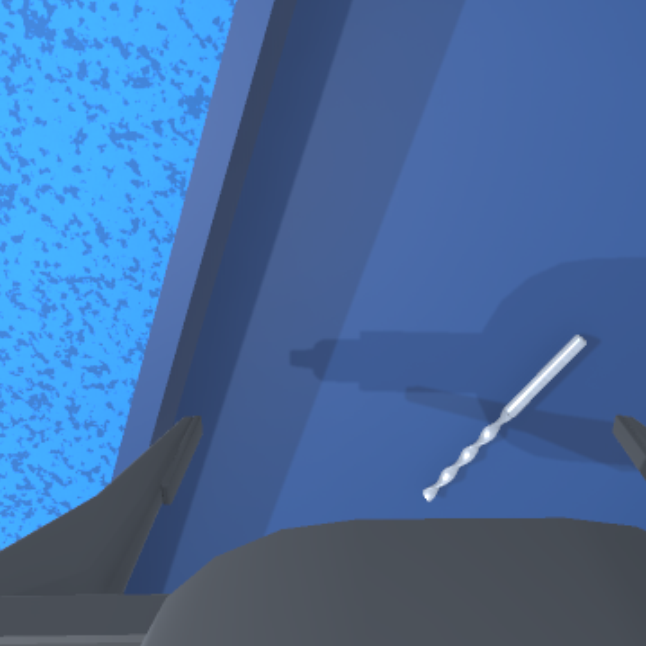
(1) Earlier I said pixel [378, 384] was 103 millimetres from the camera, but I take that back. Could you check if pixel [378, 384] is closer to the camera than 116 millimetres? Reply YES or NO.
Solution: NO.
